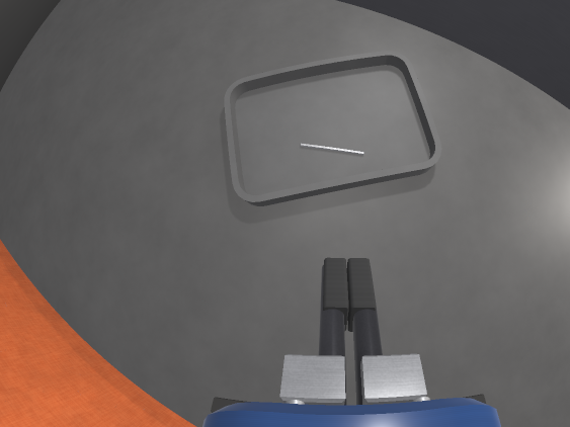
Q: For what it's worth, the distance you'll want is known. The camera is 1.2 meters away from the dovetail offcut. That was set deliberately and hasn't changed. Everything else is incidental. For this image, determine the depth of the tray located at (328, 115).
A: around 0.339 meters
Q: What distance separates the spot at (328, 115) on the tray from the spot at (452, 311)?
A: around 0.264 meters
